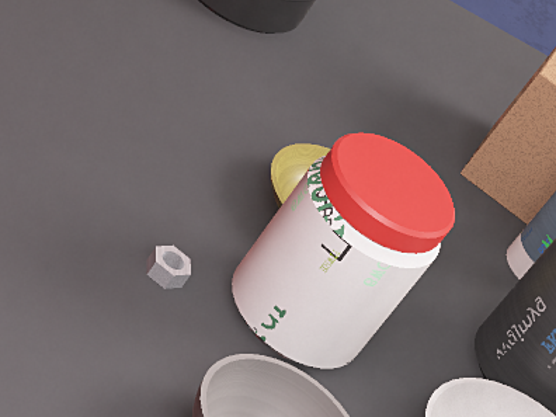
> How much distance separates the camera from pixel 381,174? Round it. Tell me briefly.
Around 37 inches.
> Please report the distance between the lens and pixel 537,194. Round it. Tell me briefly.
Maybe 46 inches.
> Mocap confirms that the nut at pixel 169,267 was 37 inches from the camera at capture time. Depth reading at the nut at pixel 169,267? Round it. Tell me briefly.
The answer is 37 inches.
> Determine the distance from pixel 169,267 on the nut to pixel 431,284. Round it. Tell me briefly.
It comes to 7 inches.
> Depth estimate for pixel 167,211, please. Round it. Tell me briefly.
That's 39 inches.
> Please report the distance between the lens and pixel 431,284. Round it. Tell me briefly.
It's 42 inches away.
